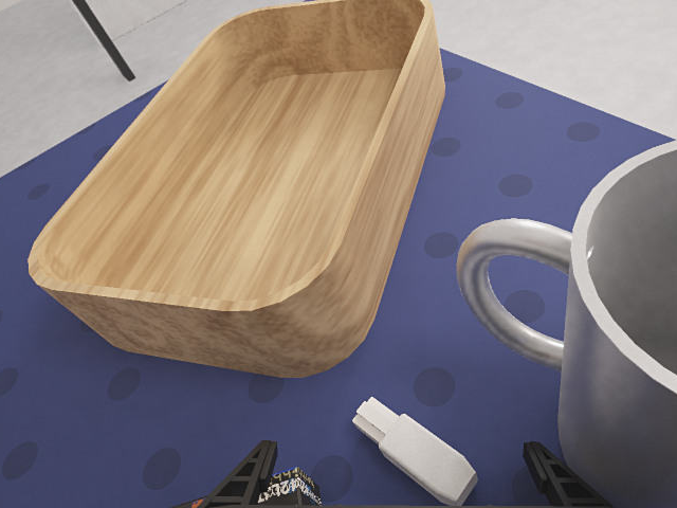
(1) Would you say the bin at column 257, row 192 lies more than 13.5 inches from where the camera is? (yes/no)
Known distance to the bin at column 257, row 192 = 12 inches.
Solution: No
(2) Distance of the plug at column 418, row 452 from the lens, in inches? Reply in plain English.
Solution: 6.8 inches.
